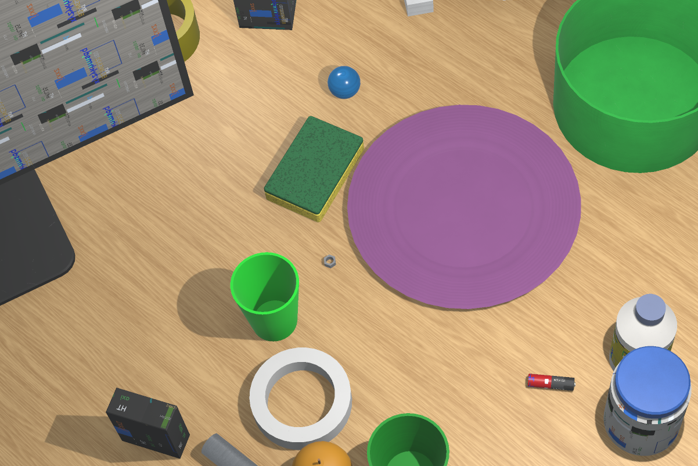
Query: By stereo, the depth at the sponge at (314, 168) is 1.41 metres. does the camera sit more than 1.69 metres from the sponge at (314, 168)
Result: no
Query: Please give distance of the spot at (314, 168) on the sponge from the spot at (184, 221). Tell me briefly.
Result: Straight line: 0.13 metres.
